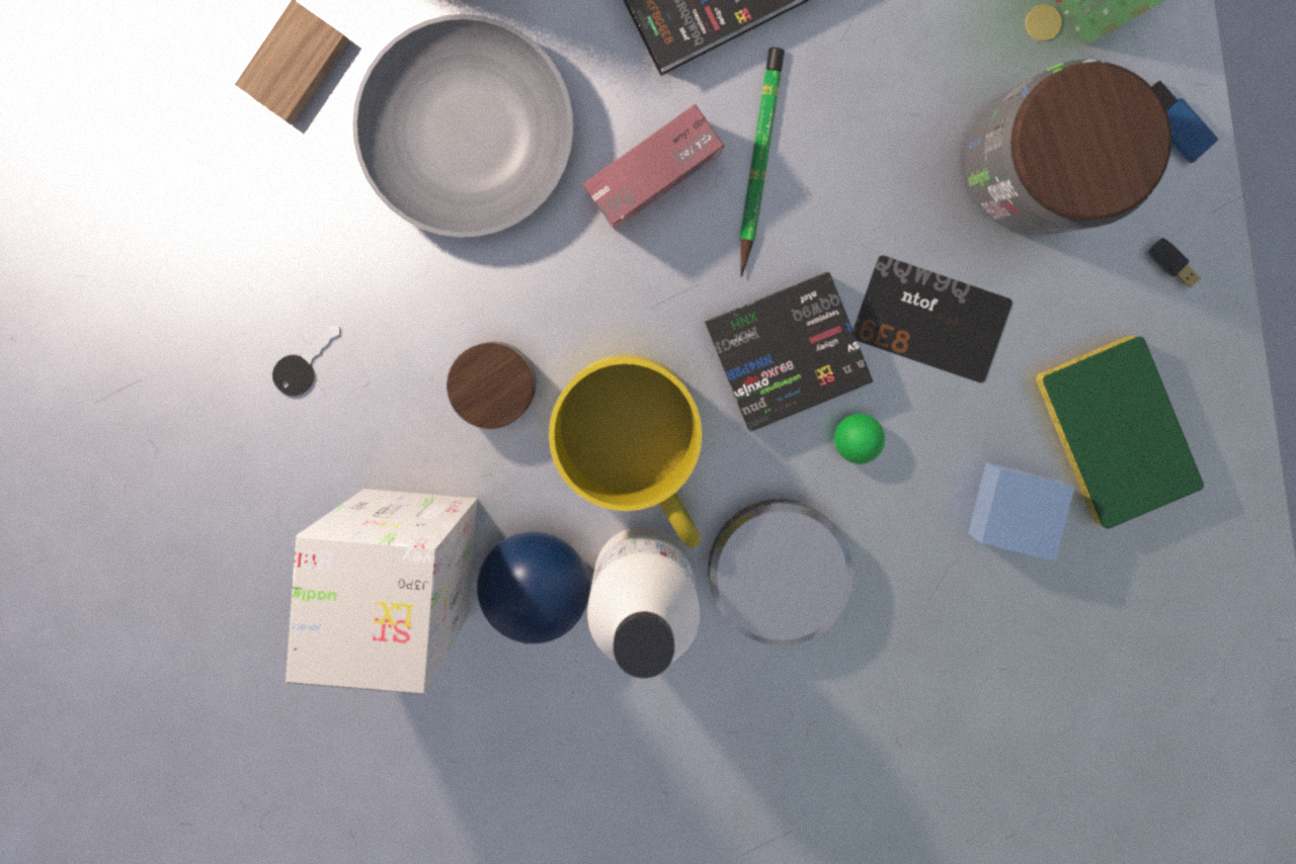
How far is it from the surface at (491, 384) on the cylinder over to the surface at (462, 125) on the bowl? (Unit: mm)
158
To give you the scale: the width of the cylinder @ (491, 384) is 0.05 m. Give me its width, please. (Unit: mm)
50
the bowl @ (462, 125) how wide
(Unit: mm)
123
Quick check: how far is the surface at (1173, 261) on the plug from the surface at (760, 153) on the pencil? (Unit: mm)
245
